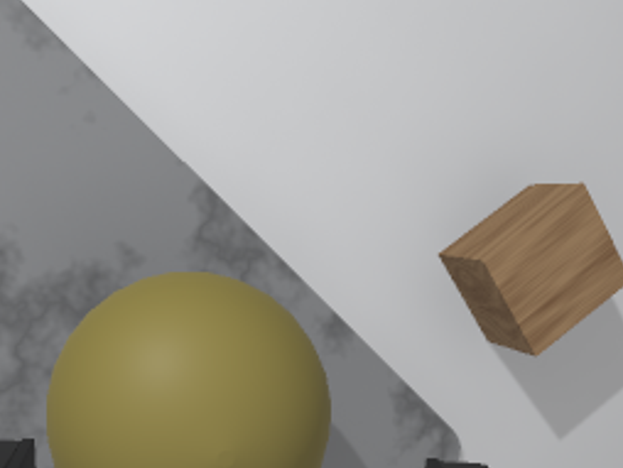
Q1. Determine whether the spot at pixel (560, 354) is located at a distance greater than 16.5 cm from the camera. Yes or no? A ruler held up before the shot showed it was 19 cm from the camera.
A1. Yes

